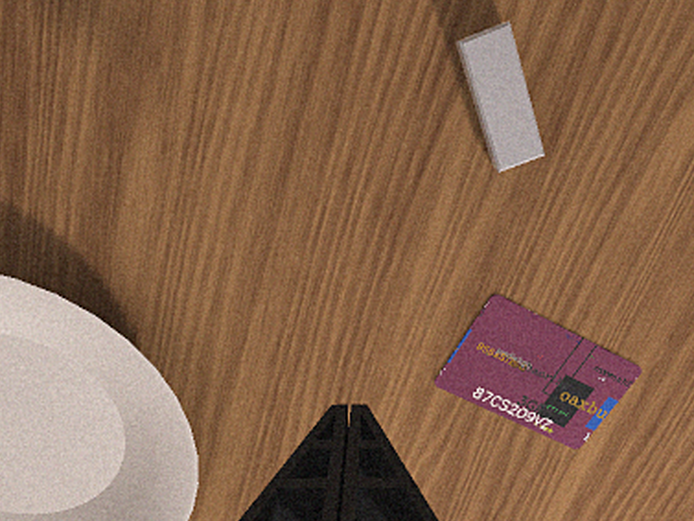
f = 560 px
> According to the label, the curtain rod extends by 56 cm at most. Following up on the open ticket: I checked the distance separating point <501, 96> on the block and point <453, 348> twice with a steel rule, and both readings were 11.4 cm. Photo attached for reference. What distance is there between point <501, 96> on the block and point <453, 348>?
11.4 cm
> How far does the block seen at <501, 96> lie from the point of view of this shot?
about 20.3 cm
